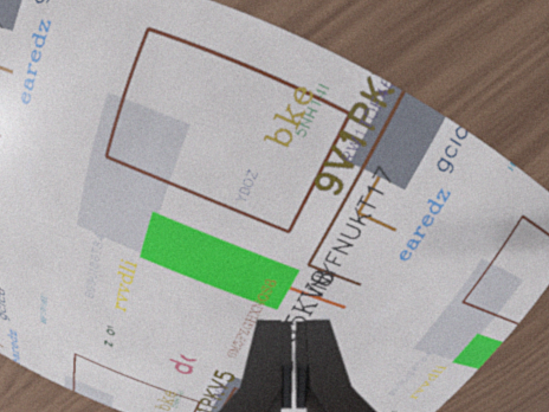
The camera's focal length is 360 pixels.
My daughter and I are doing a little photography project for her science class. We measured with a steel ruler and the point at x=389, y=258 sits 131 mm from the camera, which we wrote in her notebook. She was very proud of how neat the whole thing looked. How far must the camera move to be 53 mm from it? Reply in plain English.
Going by the figure you gave, it's 78 mm.

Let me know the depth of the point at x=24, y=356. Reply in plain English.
The depth at the point at x=24, y=356 is 160 mm.

